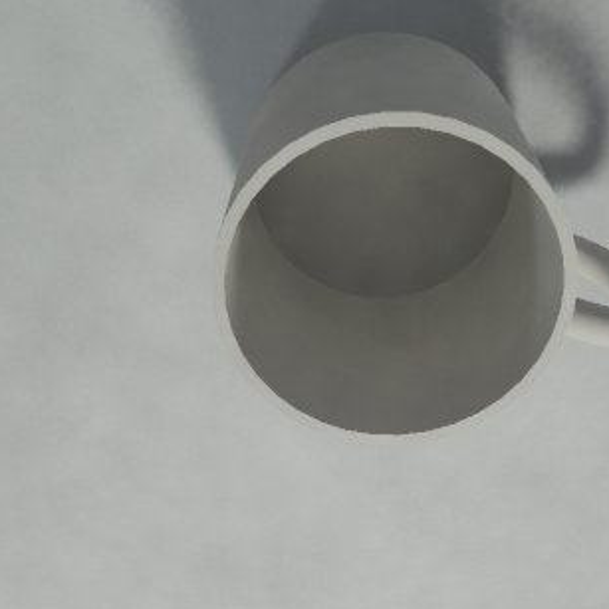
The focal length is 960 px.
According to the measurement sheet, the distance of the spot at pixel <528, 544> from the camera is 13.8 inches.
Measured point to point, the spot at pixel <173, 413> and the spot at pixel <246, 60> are 4.8 inches apart.
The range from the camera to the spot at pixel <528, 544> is 13.8 inches.
